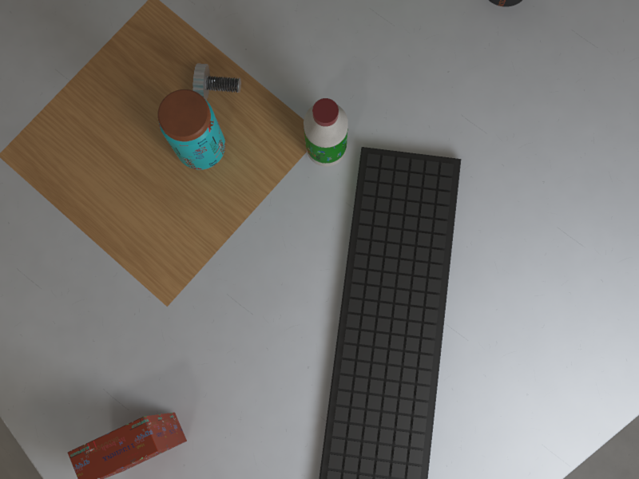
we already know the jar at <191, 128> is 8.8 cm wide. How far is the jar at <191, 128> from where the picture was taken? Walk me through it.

Actual size: about 8.8 cm (as stated)
Endpoints: (169, 144), (214, 115)
Size in the image = sqrt((214 - 169)^2 + (144 - 115)^2) = 54 px
Focal length: about 810 px
Distance = focal length * actual size / size in the image = 810 * 8.8 / 54 = 132.0 cm
